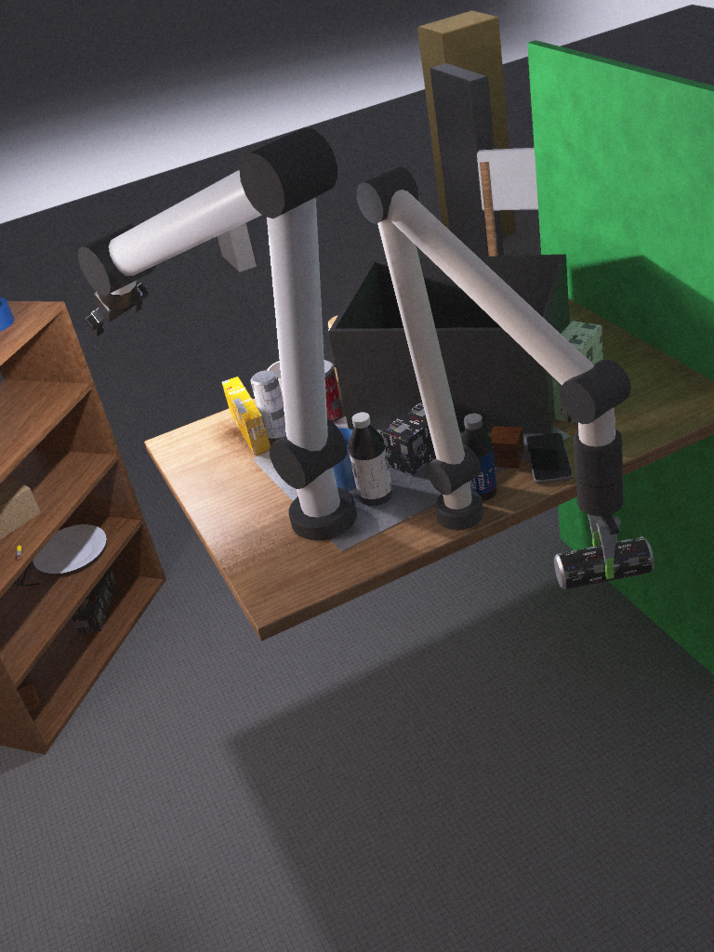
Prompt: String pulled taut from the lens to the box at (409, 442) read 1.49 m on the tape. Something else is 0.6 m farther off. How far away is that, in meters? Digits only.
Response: 2.09

